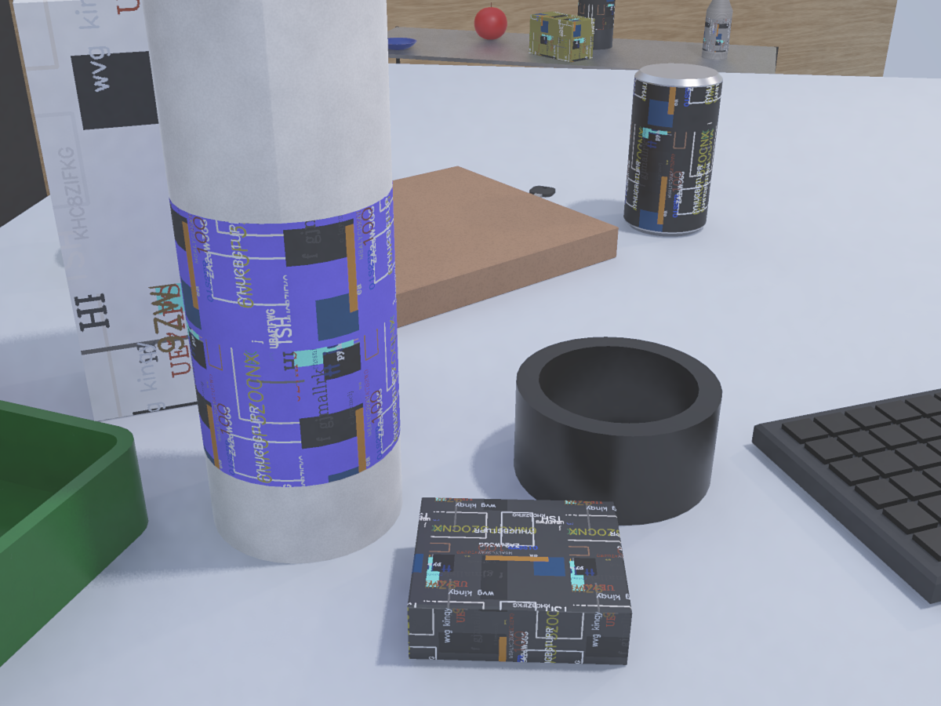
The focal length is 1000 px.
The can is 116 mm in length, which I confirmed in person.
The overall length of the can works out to 116 mm.
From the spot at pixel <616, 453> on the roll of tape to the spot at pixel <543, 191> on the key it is 422 mm.
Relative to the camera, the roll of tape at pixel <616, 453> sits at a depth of 394 mm.
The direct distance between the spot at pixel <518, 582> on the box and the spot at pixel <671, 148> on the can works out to 411 mm.
